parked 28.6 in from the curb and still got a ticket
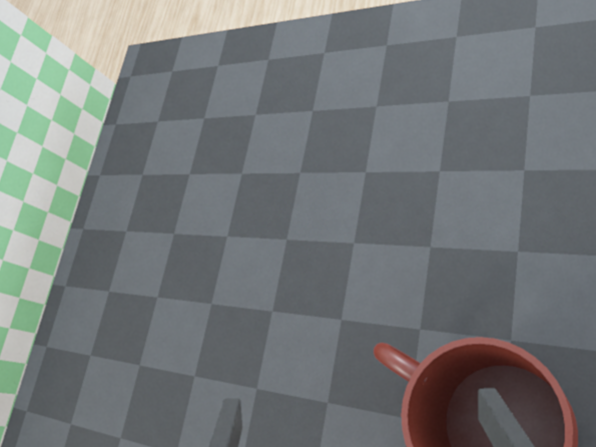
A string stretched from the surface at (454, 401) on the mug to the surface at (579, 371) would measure 2.9 in.
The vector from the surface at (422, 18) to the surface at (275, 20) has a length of 53.5 in.
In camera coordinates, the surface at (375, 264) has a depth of 16 in.
